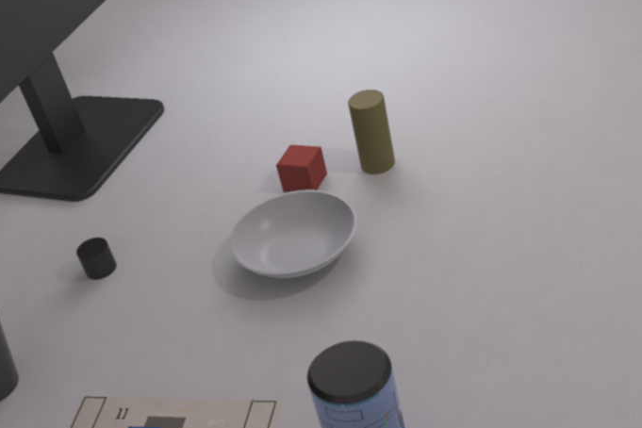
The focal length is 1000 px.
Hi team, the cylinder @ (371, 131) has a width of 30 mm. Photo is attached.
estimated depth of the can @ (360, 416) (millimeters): 590
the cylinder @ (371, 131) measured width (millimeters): 30
